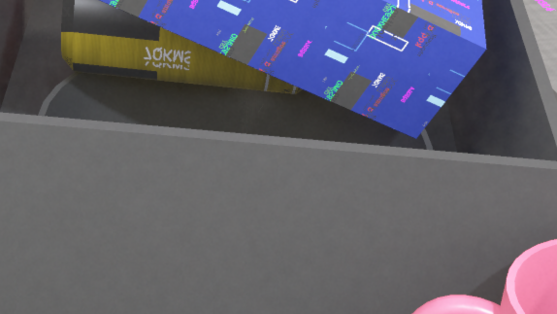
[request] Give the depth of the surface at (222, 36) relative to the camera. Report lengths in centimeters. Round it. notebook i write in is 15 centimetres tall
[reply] 62 centimetres
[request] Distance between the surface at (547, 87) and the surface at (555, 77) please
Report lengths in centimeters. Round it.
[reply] 29 centimetres
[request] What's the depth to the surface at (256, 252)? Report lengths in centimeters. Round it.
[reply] 58 centimetres
